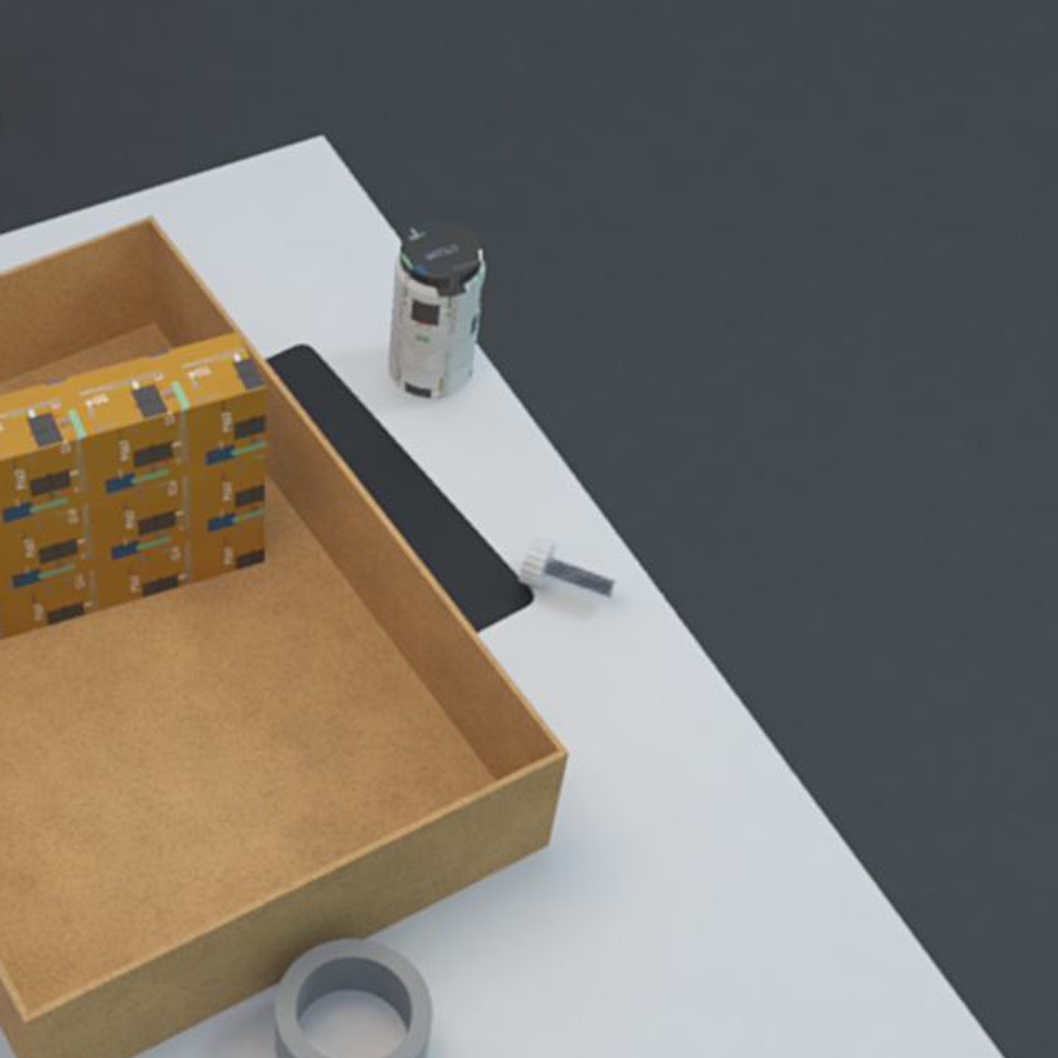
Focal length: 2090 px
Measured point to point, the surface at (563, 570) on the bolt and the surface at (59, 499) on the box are 0.4 m apart.
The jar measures 0.07 m across.
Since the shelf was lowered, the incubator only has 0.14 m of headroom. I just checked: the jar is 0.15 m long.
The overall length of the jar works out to 0.15 m.
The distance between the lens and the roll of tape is 1.41 m.
